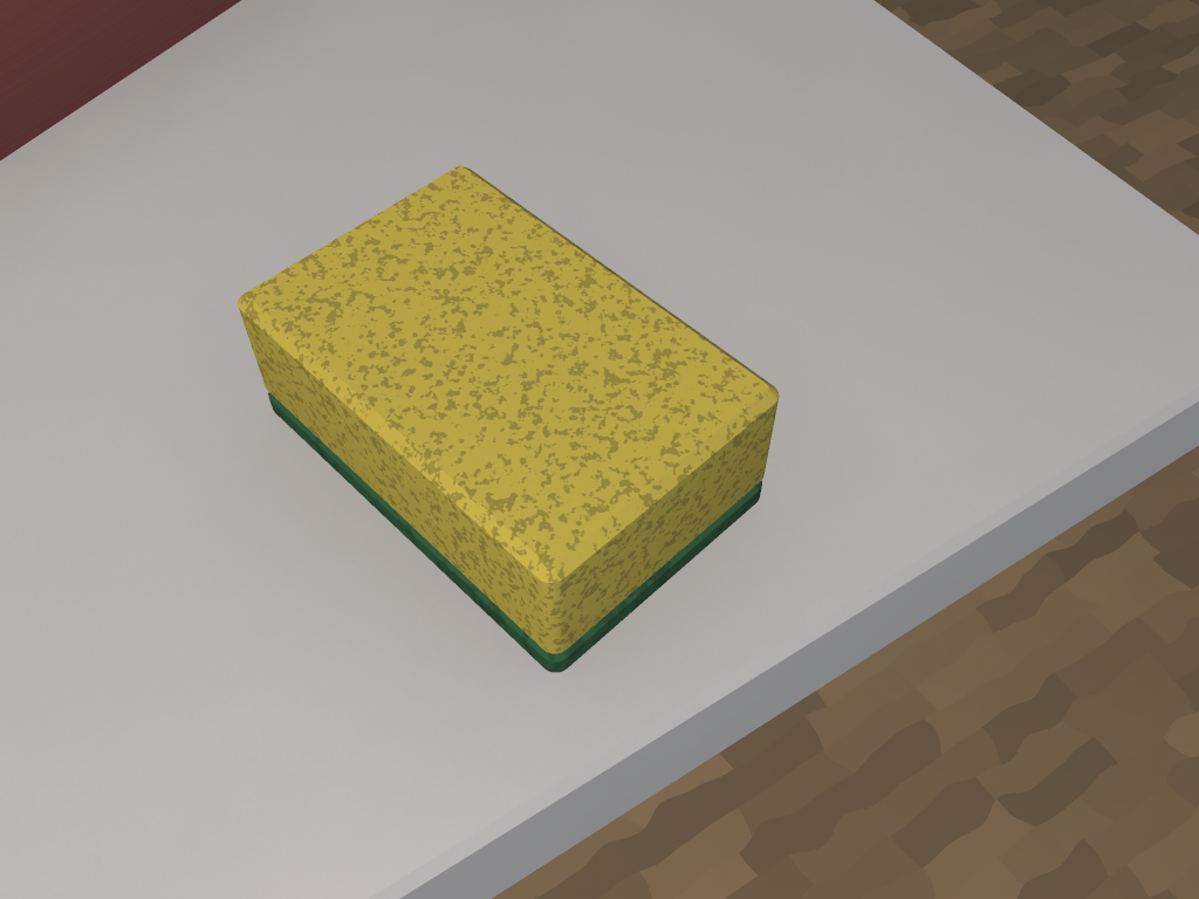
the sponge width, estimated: 6 cm.
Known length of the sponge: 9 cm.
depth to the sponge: 20 cm.
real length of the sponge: 9 cm.
